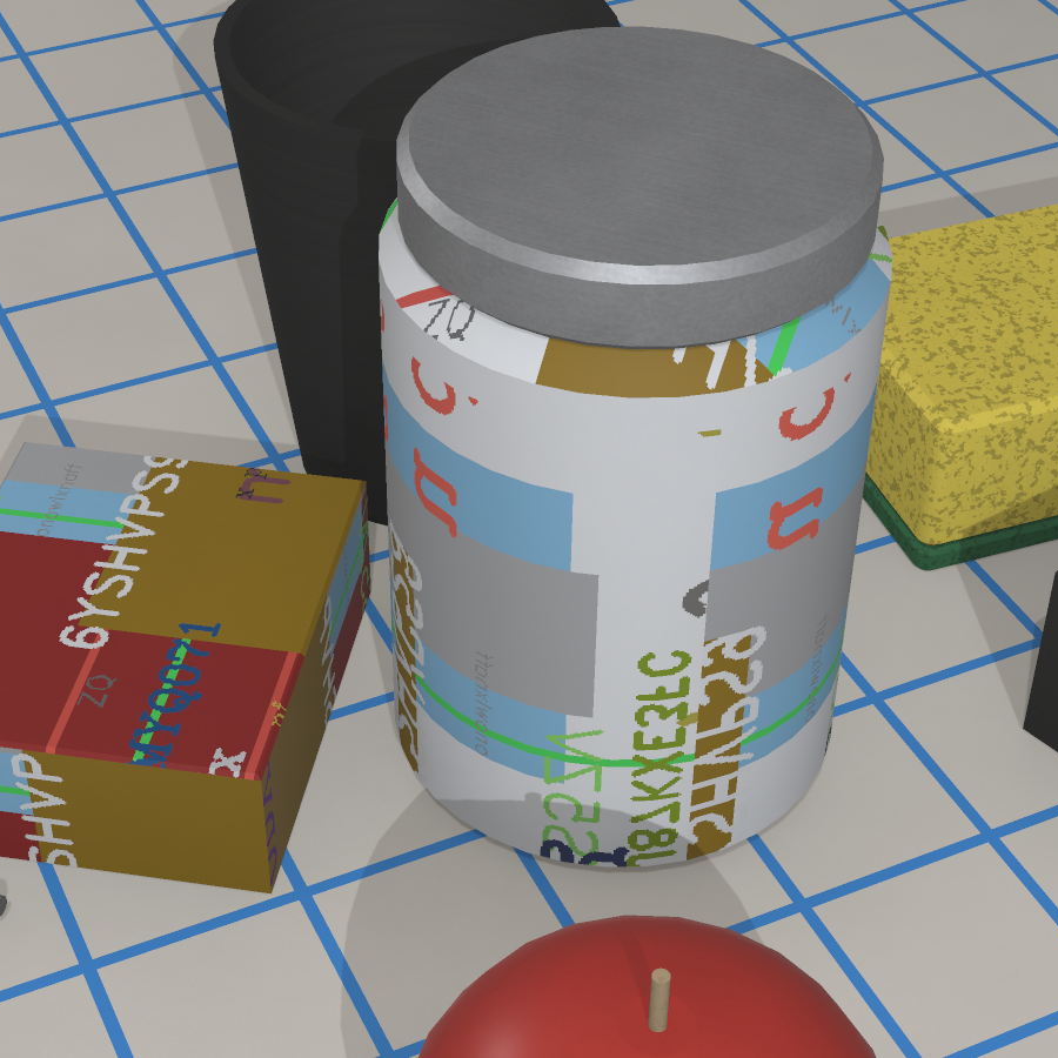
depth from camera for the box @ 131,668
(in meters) 0.418
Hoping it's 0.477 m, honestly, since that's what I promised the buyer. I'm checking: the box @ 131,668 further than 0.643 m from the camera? no
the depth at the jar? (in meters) 0.353
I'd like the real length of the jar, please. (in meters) 0.146
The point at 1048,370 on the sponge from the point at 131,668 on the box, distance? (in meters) 0.195
